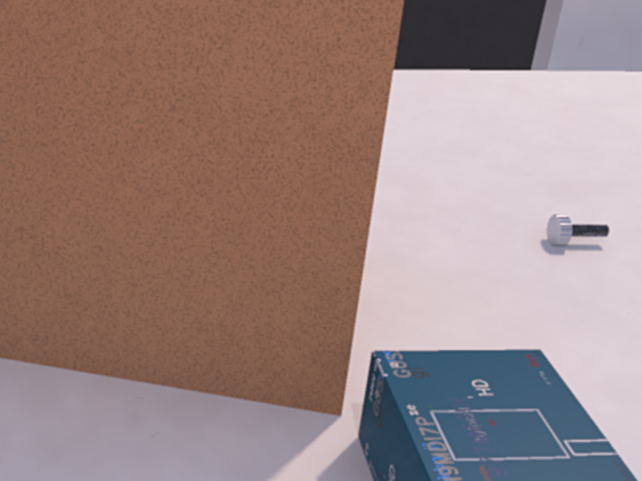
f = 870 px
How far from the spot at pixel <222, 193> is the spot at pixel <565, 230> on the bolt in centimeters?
34.8 cm
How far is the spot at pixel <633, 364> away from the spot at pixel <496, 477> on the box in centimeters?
22.8 cm
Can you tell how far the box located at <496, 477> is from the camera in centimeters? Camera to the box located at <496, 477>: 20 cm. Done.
20 cm
